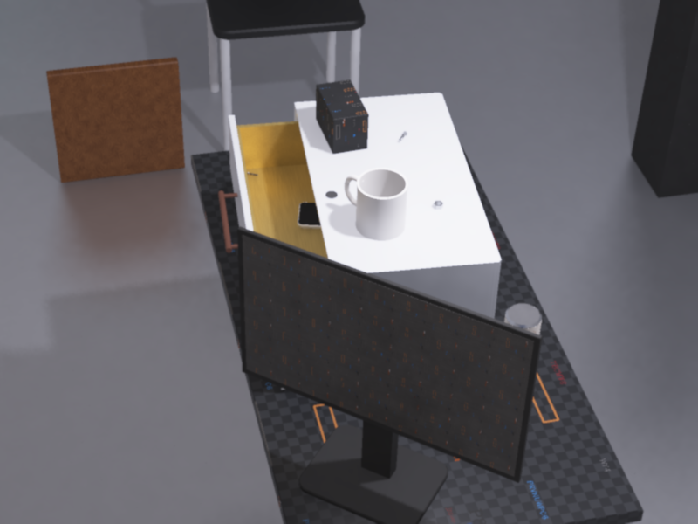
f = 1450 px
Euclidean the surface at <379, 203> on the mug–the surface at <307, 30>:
5.8 feet.
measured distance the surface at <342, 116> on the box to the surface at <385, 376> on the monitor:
1.9 feet.
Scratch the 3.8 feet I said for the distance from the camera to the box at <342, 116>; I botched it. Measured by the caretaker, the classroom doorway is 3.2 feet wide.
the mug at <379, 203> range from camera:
8.1 feet.
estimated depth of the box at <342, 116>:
8.7 feet.
